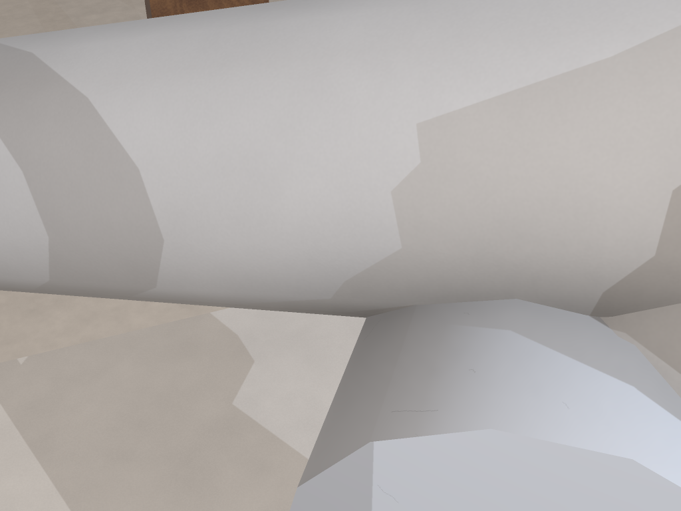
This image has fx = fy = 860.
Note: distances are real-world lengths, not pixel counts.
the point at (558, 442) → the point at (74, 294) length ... 16.2 centimeters
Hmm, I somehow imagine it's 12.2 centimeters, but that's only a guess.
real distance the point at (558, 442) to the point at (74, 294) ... 16.2 centimeters
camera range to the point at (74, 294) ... 25.5 centimeters
